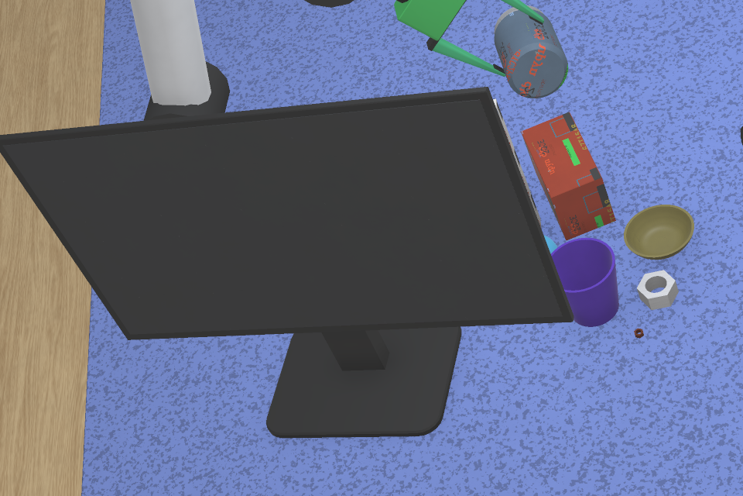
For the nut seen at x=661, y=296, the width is 0.04 meters.
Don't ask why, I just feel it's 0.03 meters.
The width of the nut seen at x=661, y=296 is 0.04 meters.
